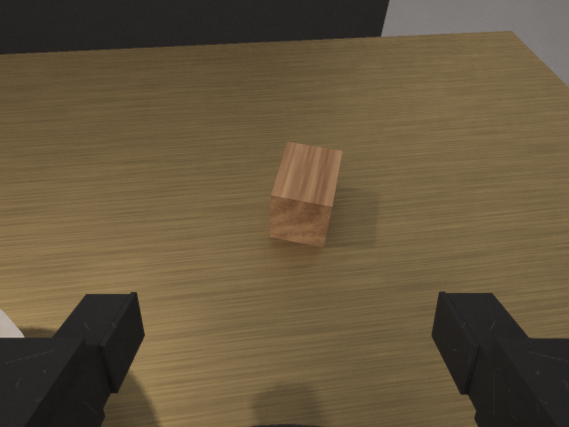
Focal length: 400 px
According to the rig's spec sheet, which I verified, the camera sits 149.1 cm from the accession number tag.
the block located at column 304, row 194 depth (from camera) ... 19 cm
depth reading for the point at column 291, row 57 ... 33.1 cm
